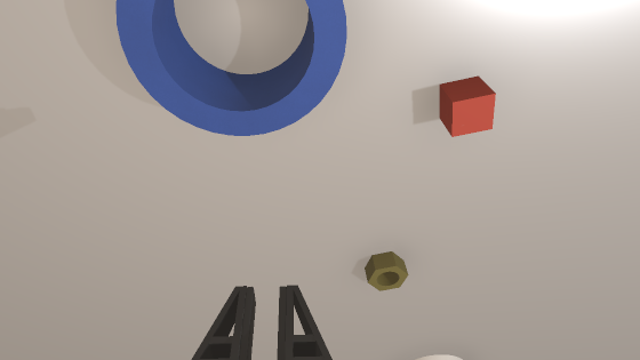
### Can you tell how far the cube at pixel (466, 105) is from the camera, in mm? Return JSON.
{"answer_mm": 244}

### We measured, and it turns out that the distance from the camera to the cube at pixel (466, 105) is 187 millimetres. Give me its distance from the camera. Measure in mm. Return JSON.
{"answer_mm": 187}

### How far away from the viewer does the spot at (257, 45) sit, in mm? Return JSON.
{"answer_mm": 180}

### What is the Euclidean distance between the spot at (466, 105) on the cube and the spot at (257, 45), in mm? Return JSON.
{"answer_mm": 101}

